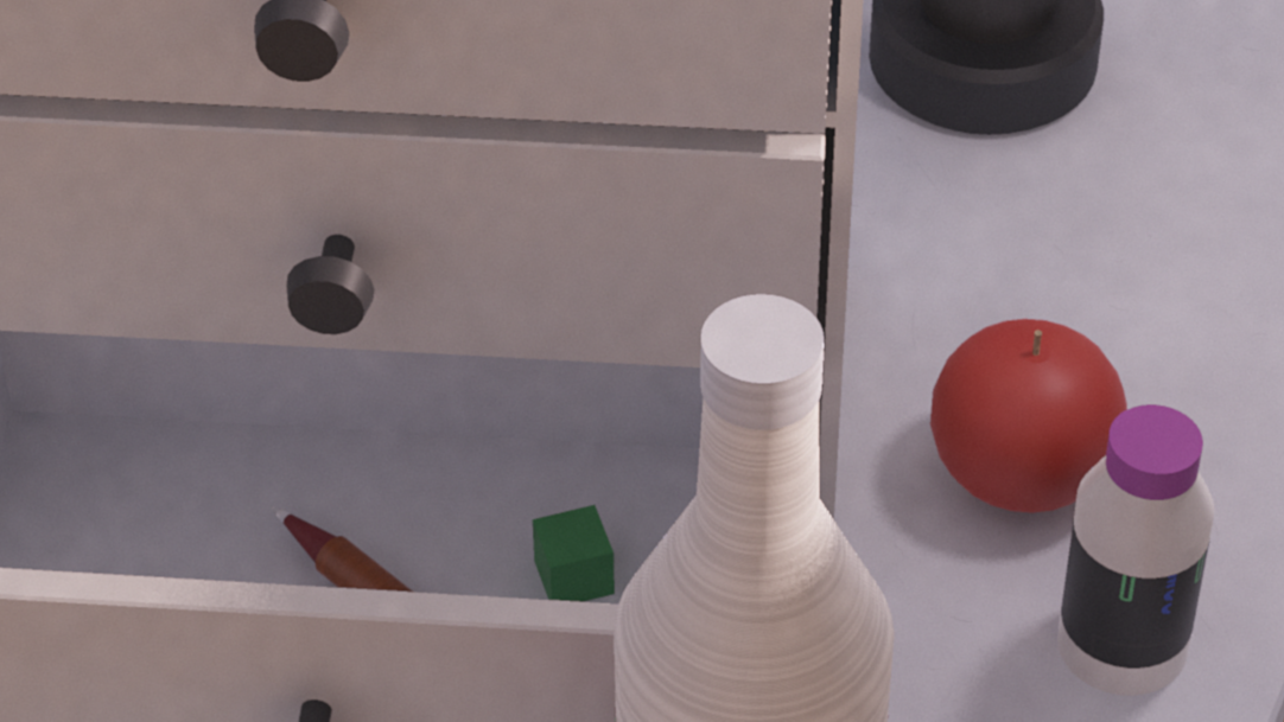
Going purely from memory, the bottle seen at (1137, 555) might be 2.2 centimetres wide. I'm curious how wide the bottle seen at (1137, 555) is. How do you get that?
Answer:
Distance from the camera: about 101.1 cm
Edge pixels: (1071, 538), (1204, 560)
Size in pixels = sqrt((1204 - 1071)^2 + (560 - 538)^2) = 135 px
Focal length: about 3080 px
Real size = distance from the camera * size in pixels / focal length = 101.1 * 135 / 3080 = 4.4 cm
